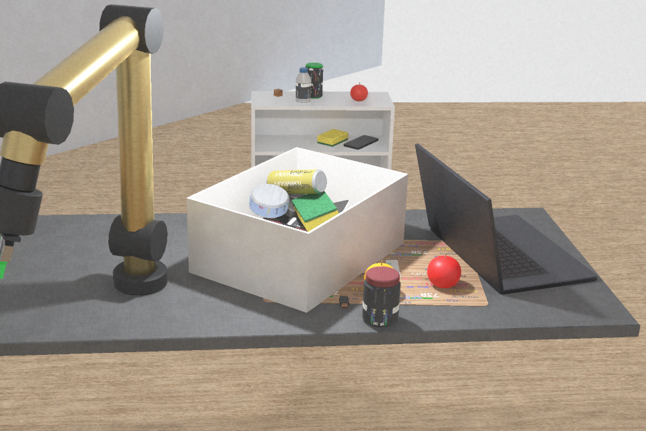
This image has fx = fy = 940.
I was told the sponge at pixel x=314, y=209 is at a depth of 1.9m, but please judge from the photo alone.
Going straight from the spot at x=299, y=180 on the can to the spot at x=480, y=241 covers 0.41m.
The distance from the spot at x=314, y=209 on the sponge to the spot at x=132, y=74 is 0.48m.
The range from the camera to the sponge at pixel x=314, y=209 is 1.99m.
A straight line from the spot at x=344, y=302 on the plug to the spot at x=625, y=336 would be 0.56m long.
